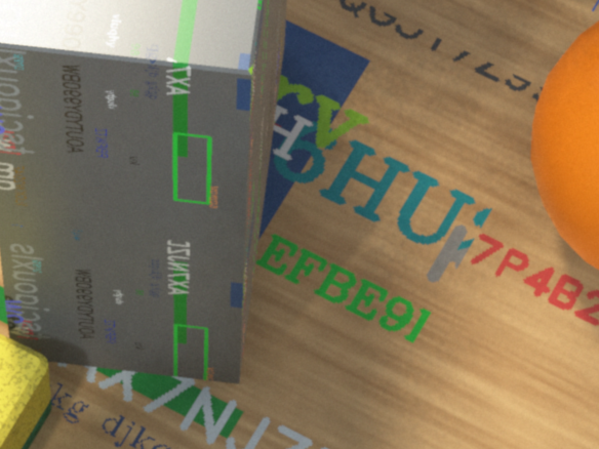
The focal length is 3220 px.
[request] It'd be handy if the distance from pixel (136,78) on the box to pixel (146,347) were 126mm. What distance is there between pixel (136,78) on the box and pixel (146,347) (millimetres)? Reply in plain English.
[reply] I get 141mm.
